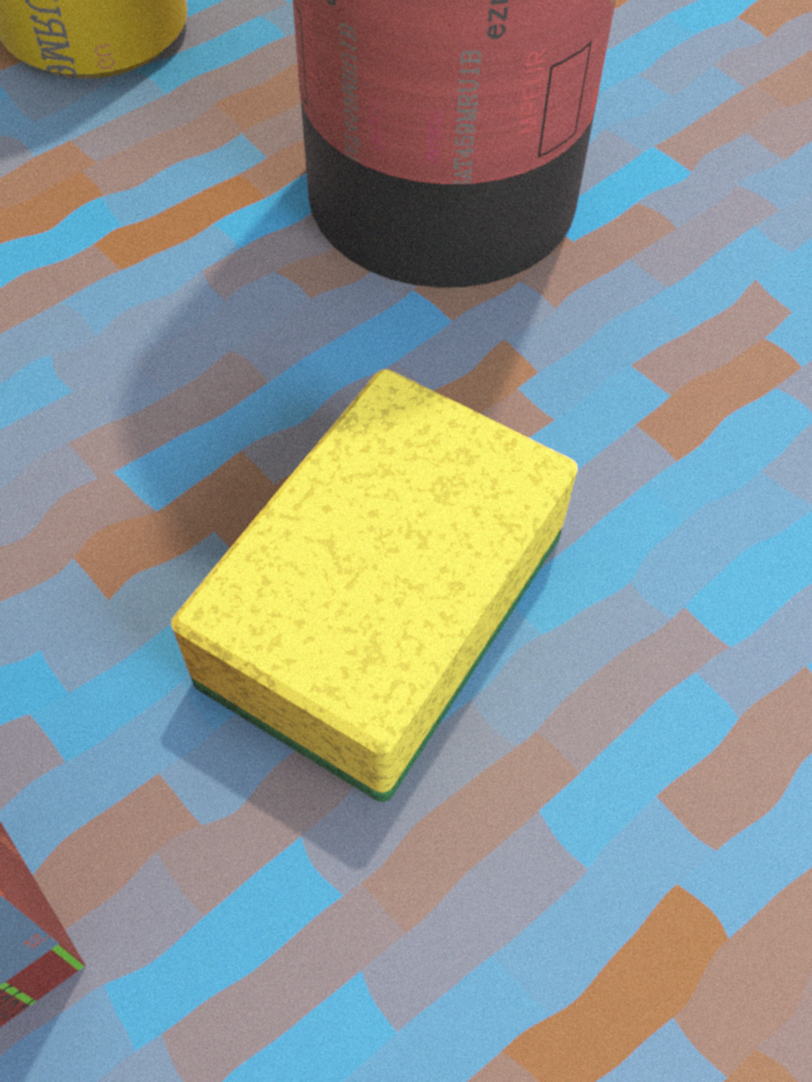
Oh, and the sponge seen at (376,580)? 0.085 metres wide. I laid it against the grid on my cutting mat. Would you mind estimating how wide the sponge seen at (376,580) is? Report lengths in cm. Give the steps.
Physical size ≈ 8.5 cm (as stated)
So the width is 8.5 cm.
